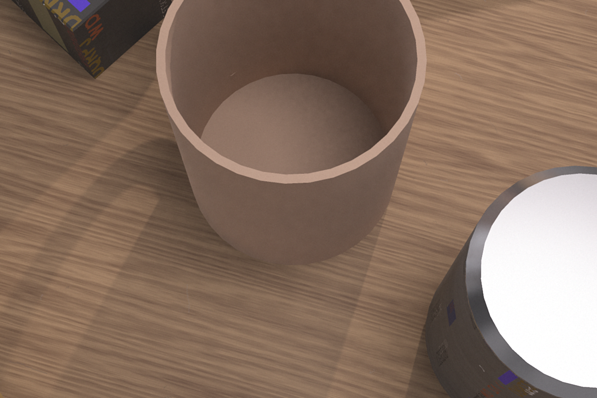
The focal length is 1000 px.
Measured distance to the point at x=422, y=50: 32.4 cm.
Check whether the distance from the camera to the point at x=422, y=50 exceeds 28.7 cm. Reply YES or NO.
YES
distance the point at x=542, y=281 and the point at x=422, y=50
8.4 cm
